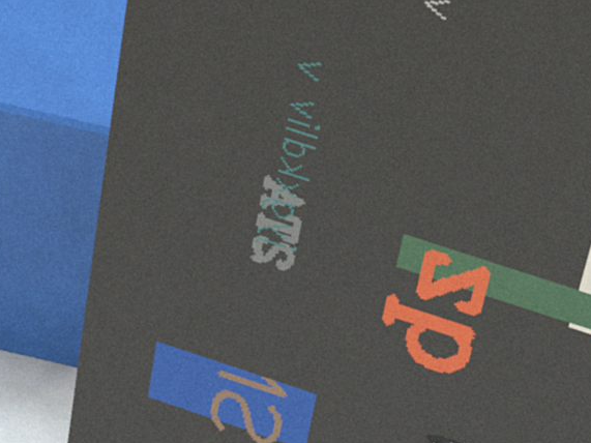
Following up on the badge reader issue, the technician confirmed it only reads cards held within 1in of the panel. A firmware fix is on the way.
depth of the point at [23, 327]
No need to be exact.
16in.
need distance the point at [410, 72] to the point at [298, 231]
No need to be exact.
1in.
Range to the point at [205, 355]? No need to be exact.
11in.
